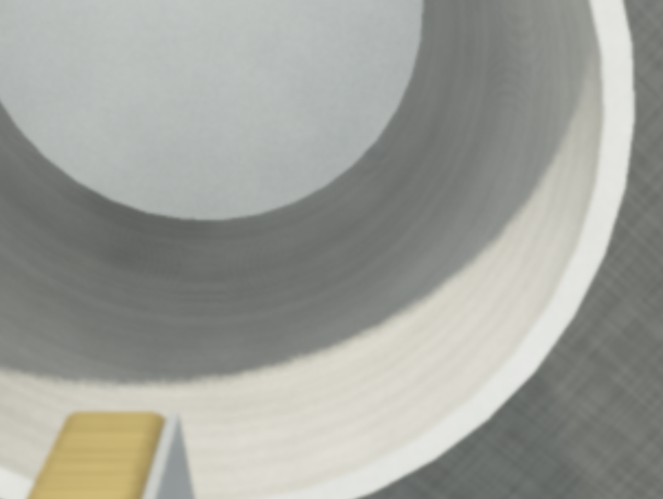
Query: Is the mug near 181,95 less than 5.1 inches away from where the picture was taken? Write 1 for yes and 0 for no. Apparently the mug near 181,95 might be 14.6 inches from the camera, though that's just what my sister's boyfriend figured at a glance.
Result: 0
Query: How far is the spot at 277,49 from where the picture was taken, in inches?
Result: 7.8
